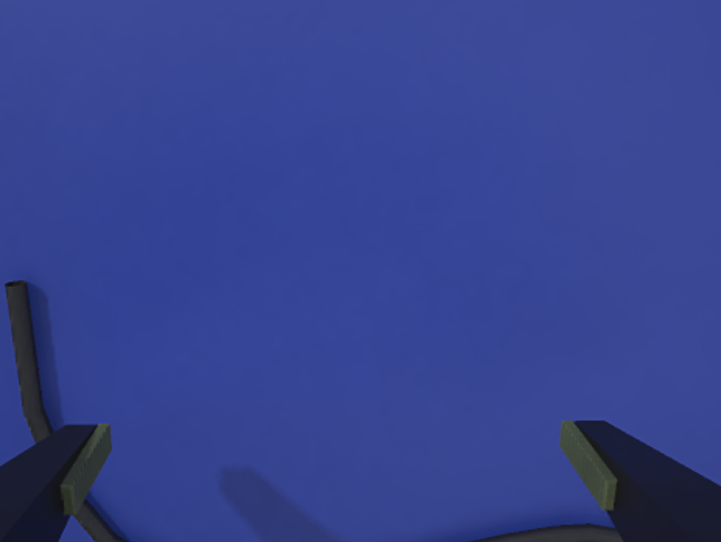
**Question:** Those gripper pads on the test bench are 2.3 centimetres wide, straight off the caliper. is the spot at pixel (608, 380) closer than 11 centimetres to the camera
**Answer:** Nope.

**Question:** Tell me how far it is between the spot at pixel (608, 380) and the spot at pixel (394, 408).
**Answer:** 5.3 centimetres.

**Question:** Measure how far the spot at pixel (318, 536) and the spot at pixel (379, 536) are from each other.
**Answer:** 1.6 centimetres.

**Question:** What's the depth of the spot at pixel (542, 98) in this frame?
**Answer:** 14.7 centimetres.

